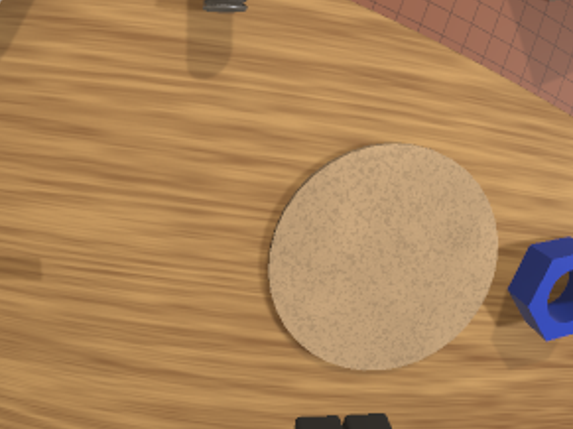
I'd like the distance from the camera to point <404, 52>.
about 20.5cm
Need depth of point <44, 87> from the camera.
about 19.3cm
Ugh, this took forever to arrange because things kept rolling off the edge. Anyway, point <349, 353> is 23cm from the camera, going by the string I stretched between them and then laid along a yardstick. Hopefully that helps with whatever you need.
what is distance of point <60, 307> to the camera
about 21.6cm
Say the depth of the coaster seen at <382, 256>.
about 22cm
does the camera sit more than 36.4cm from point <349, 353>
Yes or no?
no
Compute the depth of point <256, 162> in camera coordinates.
about 20.9cm
